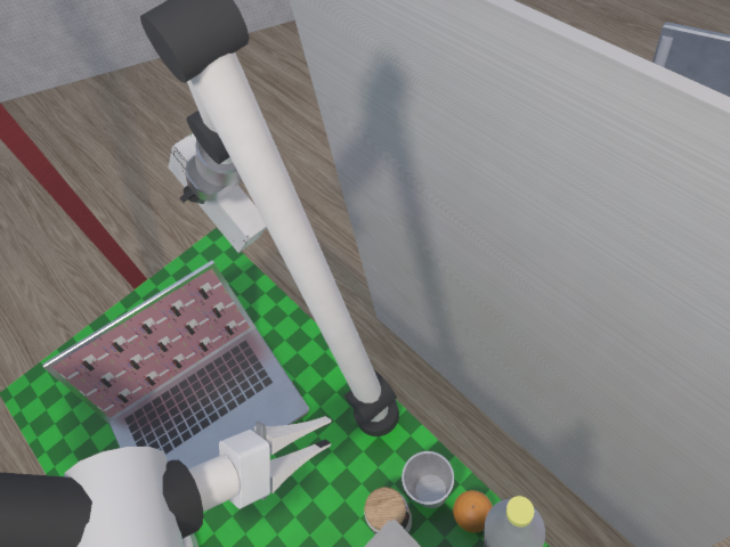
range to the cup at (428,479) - 1.02 m
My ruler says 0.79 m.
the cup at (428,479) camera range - 0.79 m
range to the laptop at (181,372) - 0.913 m
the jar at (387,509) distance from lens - 0.71 m
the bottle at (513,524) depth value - 0.545 m
